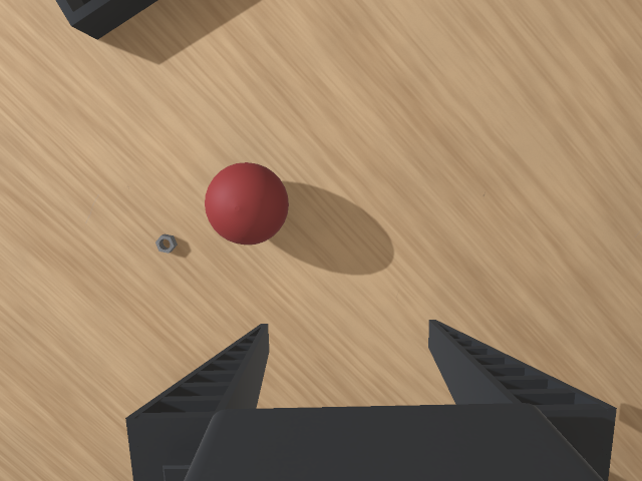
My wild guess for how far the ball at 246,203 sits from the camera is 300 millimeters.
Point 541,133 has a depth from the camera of 281 millimeters.
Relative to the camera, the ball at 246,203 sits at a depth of 243 millimeters.
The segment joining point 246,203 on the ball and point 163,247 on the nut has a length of 103 millimeters.
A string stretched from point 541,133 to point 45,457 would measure 492 millimeters.
